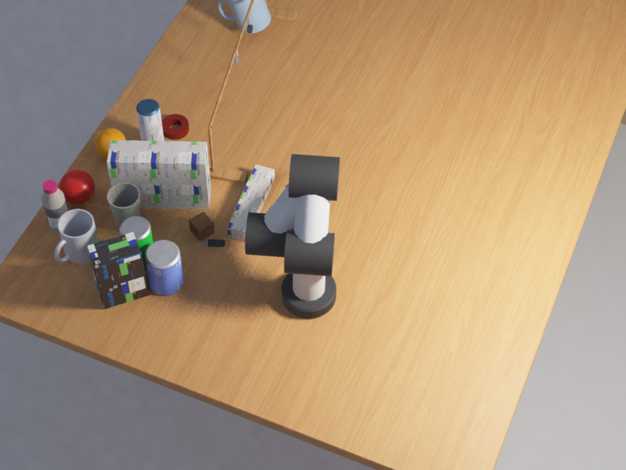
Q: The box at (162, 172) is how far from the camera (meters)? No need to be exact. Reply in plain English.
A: The camera sees the box at (162, 172) at a depth of 2.7 m.
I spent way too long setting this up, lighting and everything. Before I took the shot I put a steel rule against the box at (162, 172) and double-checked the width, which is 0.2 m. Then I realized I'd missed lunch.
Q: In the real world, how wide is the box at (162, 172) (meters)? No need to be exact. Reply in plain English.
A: The width of the box at (162, 172) is 0.2 m.
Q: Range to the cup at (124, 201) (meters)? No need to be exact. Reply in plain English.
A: The depth of the cup at (124, 201) is 2.5 m.
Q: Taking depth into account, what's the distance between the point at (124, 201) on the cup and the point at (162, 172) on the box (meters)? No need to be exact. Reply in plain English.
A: The segment joining the point at (124, 201) on the cup and the point at (162, 172) on the box has a length of 0.1 m.
